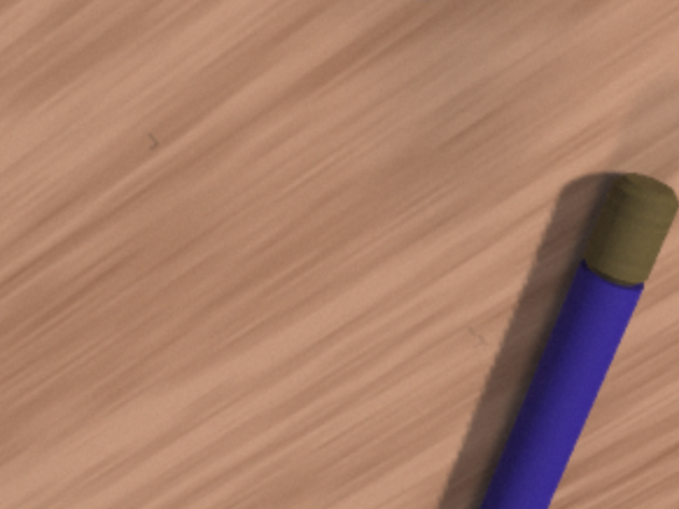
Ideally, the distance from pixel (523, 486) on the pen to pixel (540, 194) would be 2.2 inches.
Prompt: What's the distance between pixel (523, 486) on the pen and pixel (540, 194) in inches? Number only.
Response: 1.3

